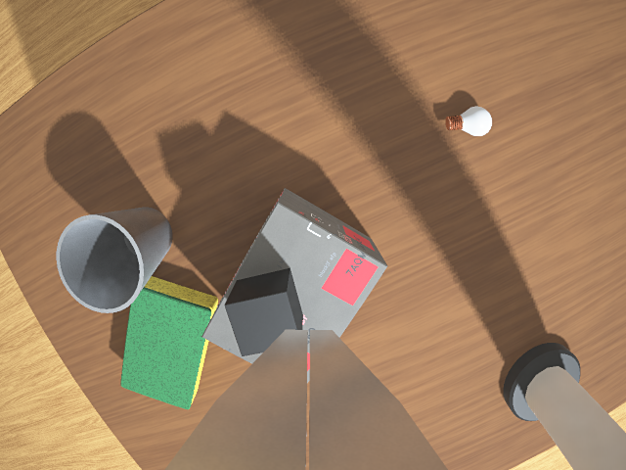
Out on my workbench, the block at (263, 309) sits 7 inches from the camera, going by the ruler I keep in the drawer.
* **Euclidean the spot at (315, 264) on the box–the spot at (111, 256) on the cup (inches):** 5
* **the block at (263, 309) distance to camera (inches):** 7
